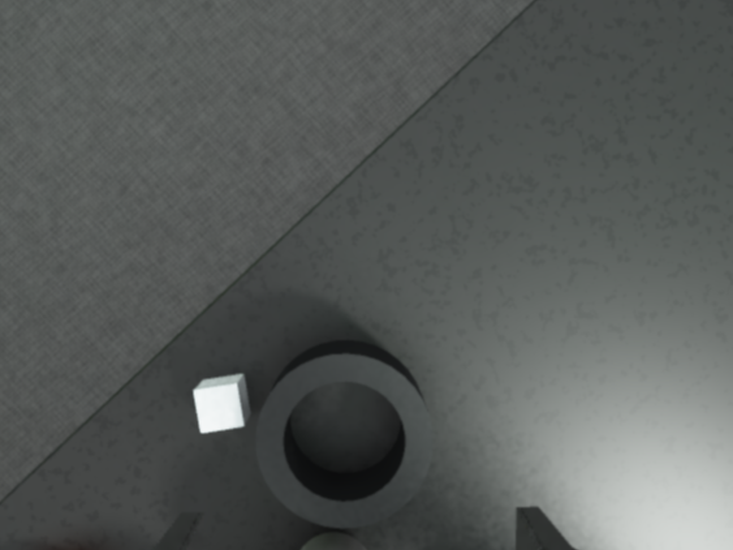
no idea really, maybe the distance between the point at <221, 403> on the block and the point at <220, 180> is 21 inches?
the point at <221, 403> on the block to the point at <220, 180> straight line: 28 inches
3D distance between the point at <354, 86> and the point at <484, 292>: 27 inches
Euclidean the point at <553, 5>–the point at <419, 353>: 10 inches
